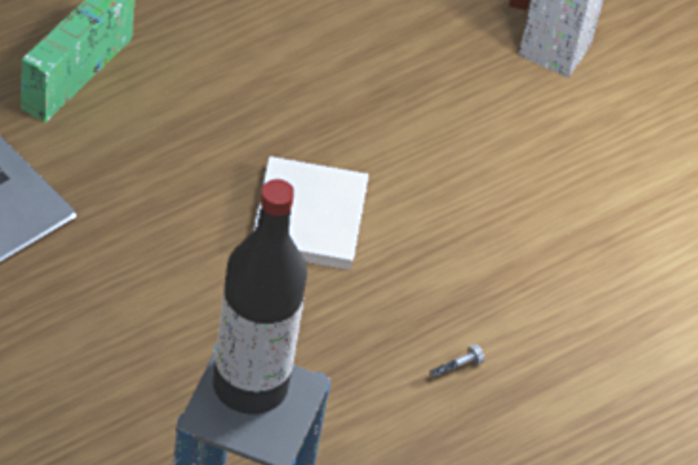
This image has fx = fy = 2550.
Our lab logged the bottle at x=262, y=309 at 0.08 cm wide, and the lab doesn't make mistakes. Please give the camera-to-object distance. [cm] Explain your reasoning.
0.08 cm can't be right, so I'll go by the picture.
True size: about 7.5 cm
Endpoints: (223, 290), (302, 302)
Apparent size = sqrt((302 - 223)^2 + (302 - 290)^2) = 80 px
Distance = focal length * true size / apparent size = 2550 * 7.5 / 80 = 239.1 cm
